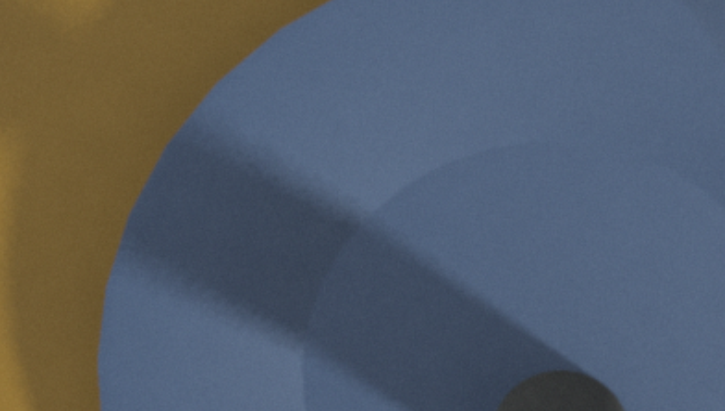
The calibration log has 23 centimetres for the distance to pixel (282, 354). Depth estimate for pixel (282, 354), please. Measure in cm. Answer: 23 centimetres.
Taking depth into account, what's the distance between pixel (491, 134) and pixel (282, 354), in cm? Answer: 5.8 centimetres.
